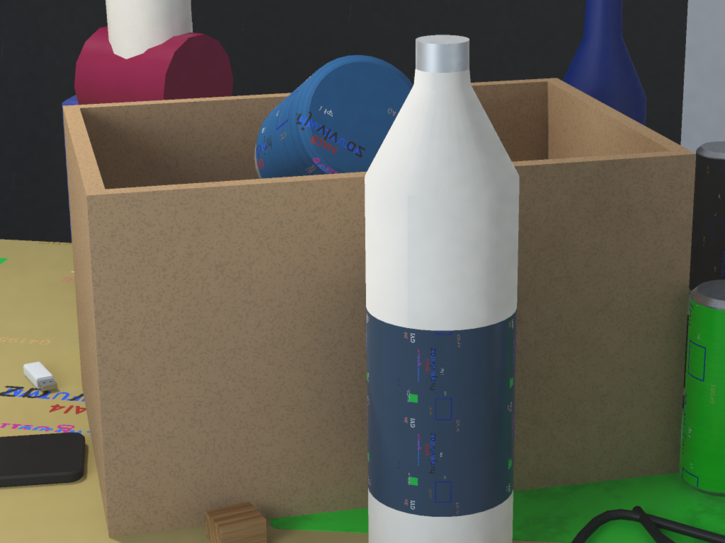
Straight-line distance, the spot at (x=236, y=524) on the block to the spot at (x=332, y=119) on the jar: 26.3 cm.
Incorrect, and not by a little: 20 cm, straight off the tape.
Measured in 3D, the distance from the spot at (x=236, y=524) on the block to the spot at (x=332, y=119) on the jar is 20 cm.
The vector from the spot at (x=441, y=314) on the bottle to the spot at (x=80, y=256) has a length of 22.9 cm.
